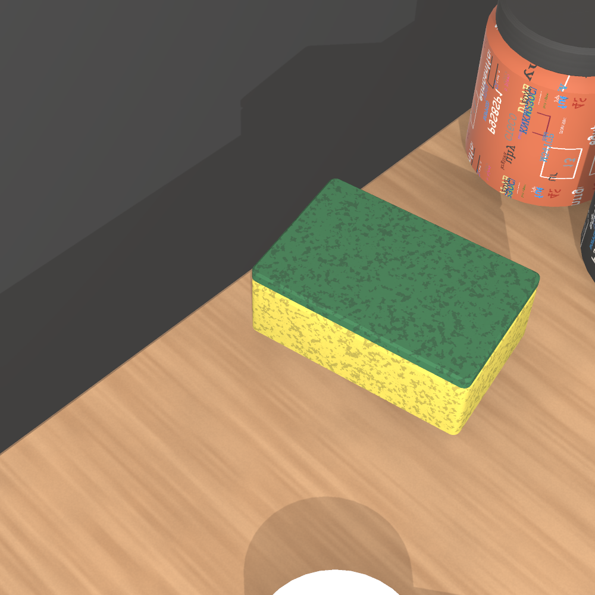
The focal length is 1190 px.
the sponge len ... 106 mm
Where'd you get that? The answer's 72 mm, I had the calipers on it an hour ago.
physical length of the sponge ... 72 mm
